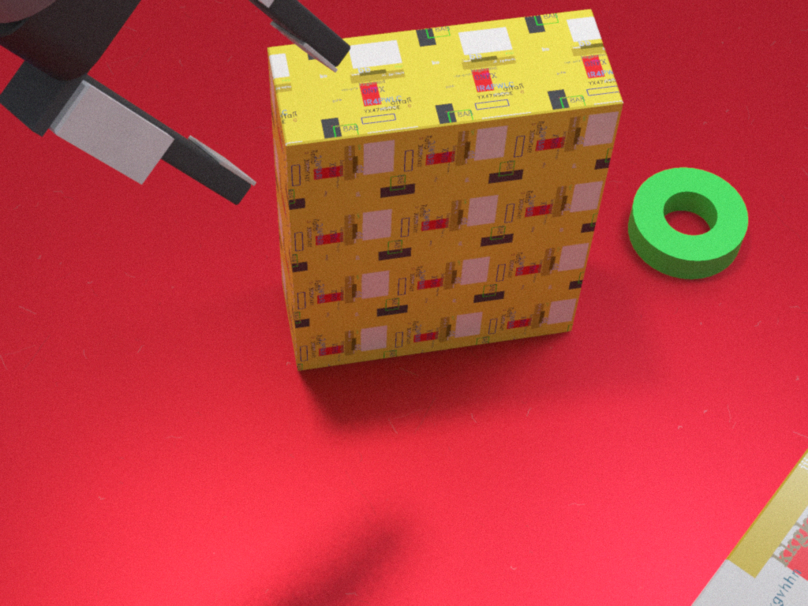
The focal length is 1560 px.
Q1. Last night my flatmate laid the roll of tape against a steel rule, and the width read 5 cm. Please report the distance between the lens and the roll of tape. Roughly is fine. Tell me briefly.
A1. Depth: 68 cm.

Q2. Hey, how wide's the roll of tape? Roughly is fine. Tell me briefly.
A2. Based on your figure, 5 cm.

